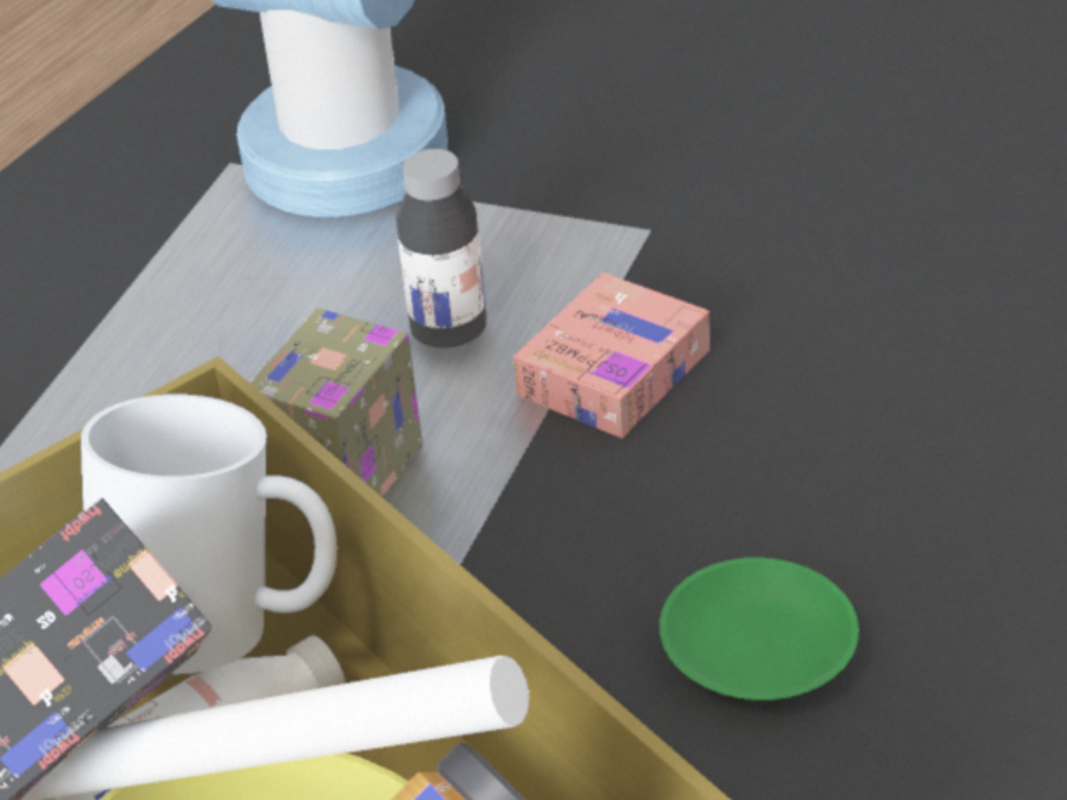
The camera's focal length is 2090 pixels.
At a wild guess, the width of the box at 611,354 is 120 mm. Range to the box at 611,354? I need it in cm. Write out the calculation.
True size ≈ 9.1 cm
Edge pixels: (555, 410), (666, 297)
Apparent size = √((666 − 555)² + (410 − 297)²) = 158 px
Distance = focal length × true size / apparent size = 2090 × 9.1 / 158 = 120.4 cm
